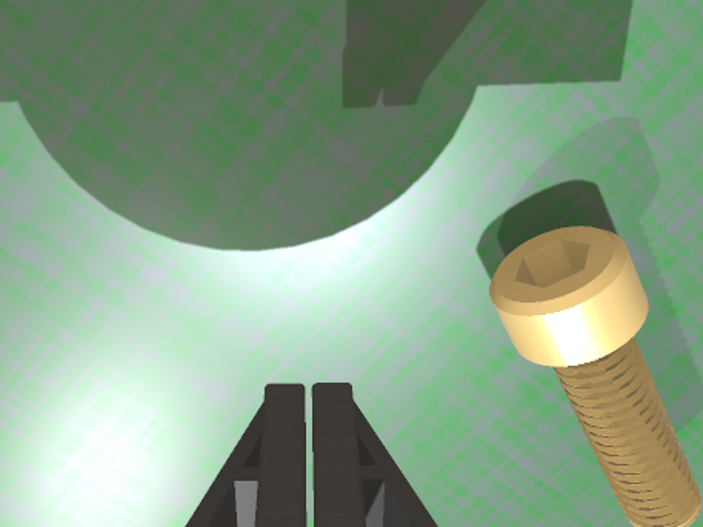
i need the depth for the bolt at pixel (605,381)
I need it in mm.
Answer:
About 144 millimetres
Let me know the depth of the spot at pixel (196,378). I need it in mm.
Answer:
About 159 millimetres
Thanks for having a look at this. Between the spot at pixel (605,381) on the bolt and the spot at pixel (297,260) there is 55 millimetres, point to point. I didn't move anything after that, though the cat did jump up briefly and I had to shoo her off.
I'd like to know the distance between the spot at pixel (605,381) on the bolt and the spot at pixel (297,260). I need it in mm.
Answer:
55 millimetres
